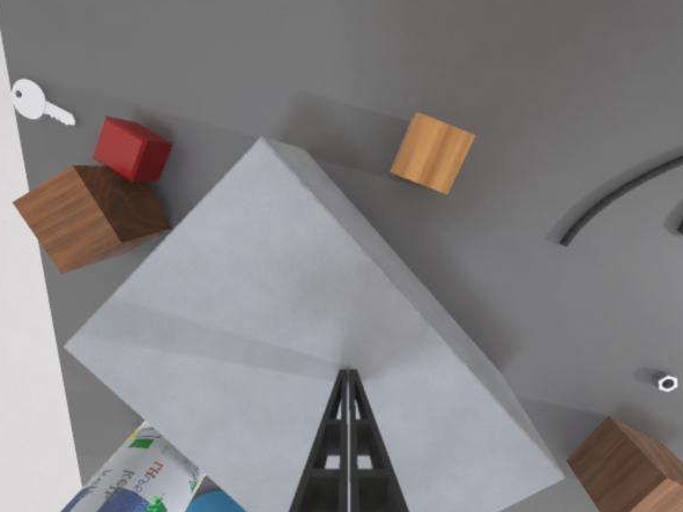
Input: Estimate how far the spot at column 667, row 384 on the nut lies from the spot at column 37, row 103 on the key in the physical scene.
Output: ~15.9 inches
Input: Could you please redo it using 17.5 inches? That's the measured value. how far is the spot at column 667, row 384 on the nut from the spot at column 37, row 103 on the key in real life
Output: 17.5 inches
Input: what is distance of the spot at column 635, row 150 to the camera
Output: ~6.9 inches
